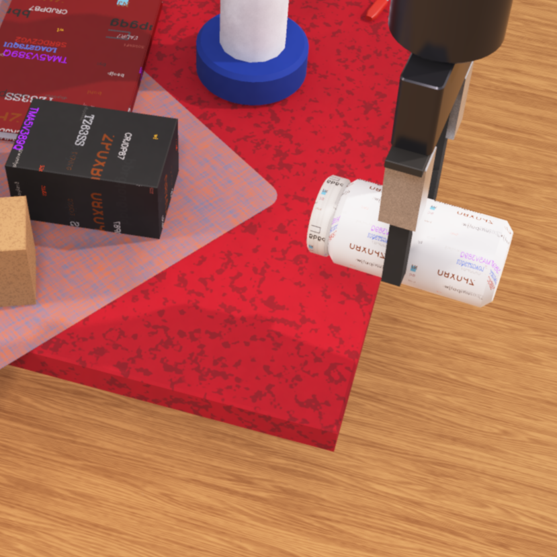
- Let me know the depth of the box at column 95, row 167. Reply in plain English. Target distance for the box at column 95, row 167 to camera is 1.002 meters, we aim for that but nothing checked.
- I'd say 0.85 meters.
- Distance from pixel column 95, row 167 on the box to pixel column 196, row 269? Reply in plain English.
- Close to 0.11 meters.
